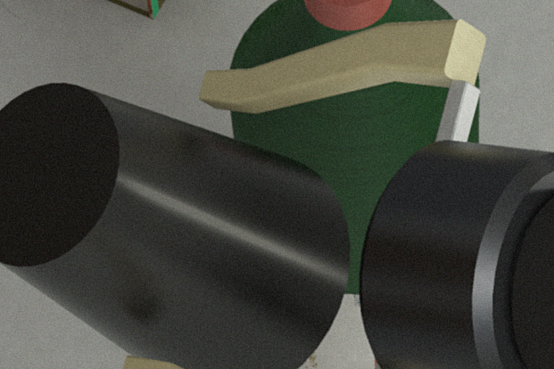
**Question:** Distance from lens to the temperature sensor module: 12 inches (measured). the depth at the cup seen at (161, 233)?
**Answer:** About 43.8 inches.

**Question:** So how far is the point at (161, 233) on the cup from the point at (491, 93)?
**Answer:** About 18.8 inches.

